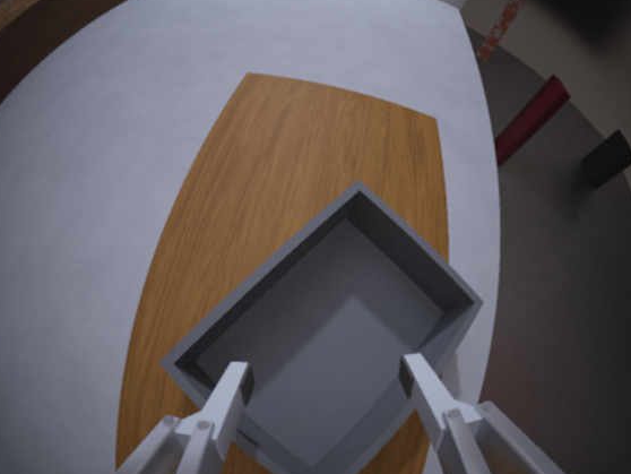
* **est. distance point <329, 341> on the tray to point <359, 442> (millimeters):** 79
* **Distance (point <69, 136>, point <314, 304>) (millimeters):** 392
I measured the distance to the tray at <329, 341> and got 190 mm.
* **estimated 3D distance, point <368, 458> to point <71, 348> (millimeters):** 256
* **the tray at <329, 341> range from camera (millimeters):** 190
